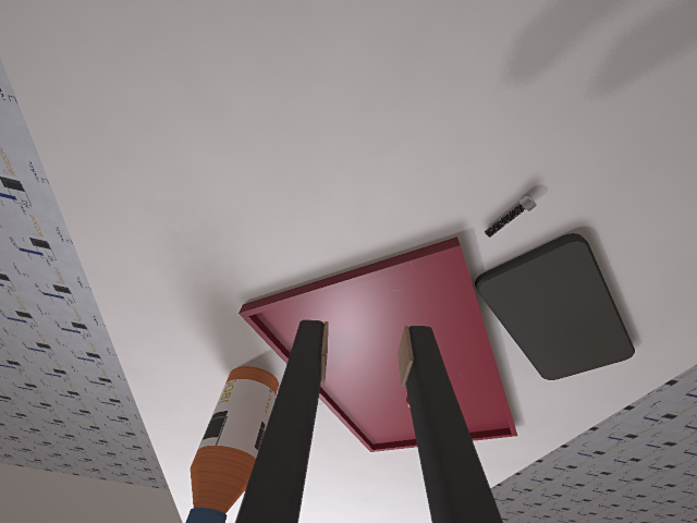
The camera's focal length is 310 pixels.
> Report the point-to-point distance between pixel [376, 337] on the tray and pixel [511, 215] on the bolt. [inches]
6 inches.
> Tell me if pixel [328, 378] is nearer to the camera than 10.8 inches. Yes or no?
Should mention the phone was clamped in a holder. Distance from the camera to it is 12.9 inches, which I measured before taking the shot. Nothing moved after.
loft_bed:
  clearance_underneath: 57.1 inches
No.
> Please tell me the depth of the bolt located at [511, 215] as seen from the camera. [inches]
7.6 inches.
